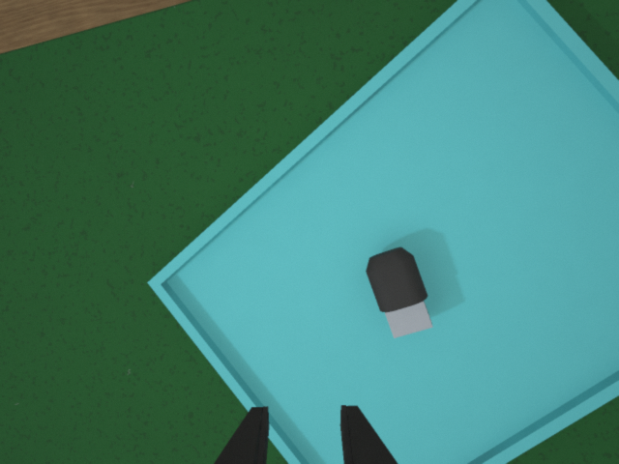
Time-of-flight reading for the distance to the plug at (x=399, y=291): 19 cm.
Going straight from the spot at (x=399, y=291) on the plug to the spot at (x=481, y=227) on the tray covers 5 cm.
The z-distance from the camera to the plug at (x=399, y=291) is 19 cm.
